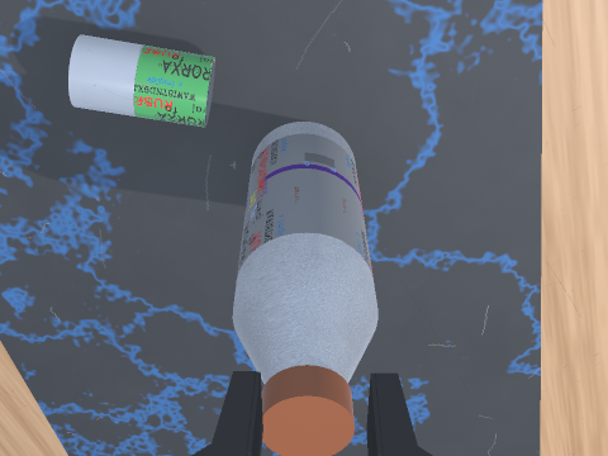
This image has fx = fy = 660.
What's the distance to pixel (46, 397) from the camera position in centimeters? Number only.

44.6

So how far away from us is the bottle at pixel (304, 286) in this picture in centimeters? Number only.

23.1

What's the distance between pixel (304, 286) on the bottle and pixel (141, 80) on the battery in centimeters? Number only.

12.9

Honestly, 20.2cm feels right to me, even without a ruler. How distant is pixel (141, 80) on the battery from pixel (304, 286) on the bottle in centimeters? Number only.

12.9

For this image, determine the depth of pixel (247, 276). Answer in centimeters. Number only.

24.6

